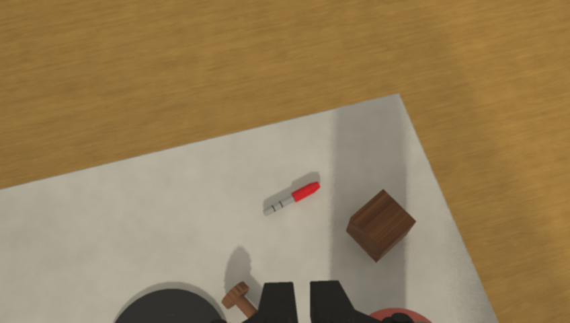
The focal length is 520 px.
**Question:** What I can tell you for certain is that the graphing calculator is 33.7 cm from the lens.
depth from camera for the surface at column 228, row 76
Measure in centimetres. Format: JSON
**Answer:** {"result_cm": 154.4}

